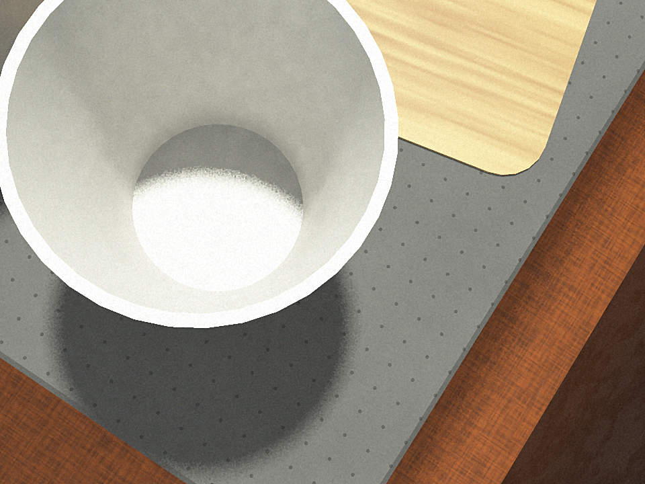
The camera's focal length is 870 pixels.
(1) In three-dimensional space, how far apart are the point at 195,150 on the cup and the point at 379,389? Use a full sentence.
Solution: The direct distance between the point at 195,150 on the cup and the point at 379,389 works out to 3.9 inches.
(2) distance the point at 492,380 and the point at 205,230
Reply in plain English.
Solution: Straight-line distance, the point at 492,380 to the point at 205,230: 37.2 inches.
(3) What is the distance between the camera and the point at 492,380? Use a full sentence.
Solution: In camera coordinates, the point at 492,380 has a depth of 46.1 inches.
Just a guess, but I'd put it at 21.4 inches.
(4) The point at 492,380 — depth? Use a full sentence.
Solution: Along the camera's viewing axis, the point at 492,380 is 46.1 inches out.
